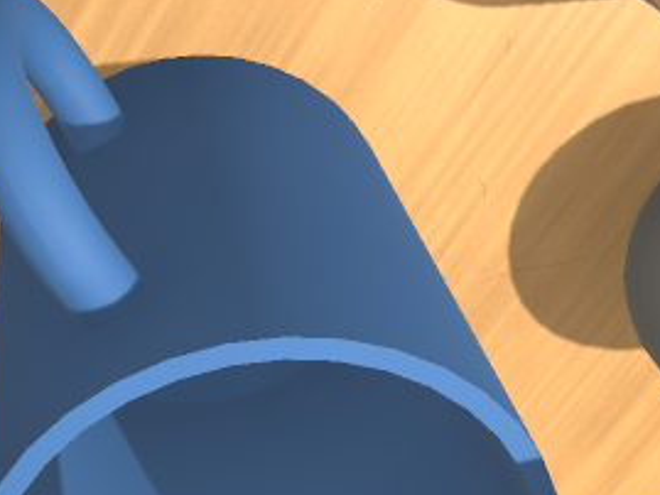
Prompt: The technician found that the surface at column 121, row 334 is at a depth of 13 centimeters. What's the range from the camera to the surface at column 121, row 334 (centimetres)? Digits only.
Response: 13

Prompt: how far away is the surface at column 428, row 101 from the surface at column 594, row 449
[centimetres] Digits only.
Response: 8

